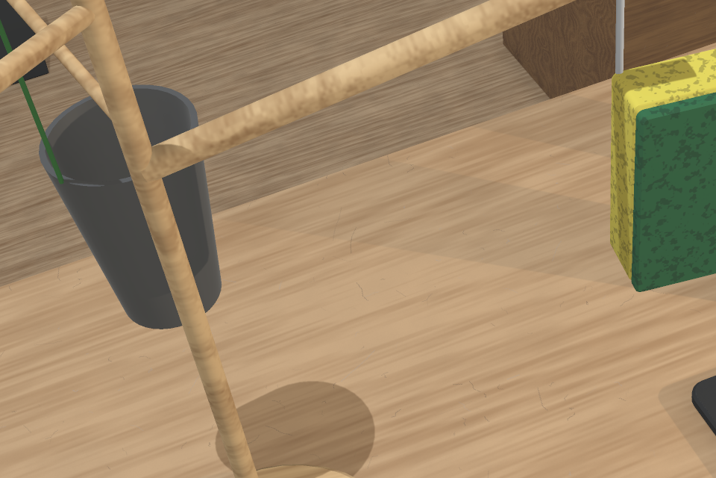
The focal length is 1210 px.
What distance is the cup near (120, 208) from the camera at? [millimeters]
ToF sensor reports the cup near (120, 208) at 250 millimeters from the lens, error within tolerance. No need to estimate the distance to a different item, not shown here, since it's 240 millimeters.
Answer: 250 millimeters
